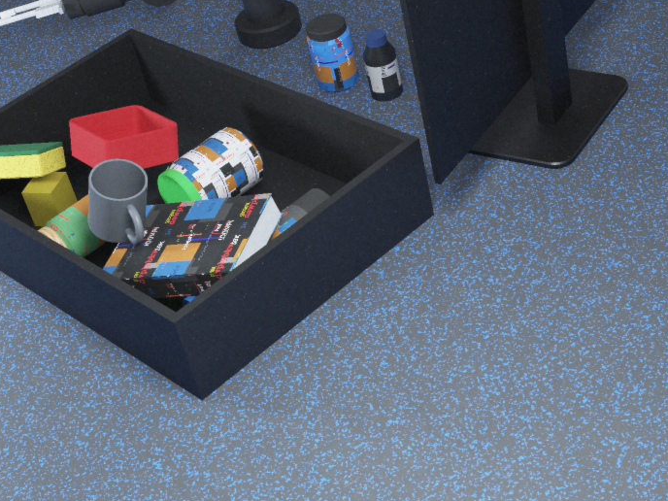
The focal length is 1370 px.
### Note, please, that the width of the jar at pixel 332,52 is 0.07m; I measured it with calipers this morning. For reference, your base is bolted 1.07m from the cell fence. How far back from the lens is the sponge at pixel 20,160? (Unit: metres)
approximately 2.14m

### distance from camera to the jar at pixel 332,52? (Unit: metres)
approximately 2.29m

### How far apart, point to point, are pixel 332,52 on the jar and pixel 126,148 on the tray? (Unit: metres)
approximately 0.44m

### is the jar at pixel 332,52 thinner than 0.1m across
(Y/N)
Y

